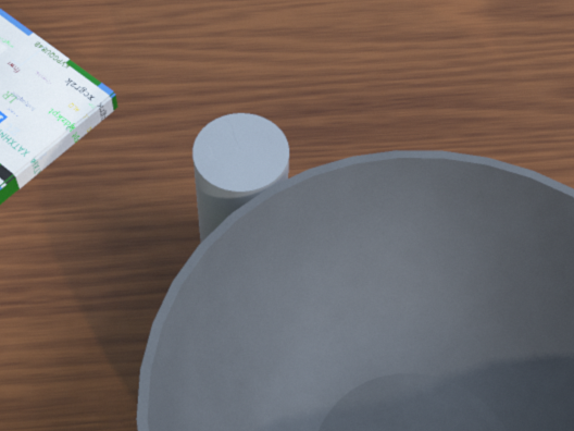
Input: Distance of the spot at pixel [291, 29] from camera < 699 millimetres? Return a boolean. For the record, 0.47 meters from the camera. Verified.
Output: True
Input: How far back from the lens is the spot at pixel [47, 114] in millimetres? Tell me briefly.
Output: 431 millimetres.
